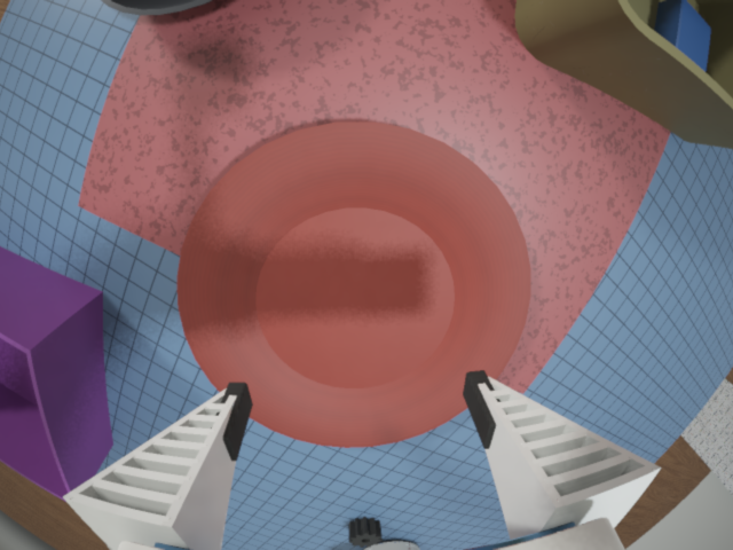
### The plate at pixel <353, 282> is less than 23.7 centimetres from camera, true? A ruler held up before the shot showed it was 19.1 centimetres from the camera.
yes

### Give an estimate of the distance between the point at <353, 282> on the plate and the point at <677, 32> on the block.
about 25.7 centimetres

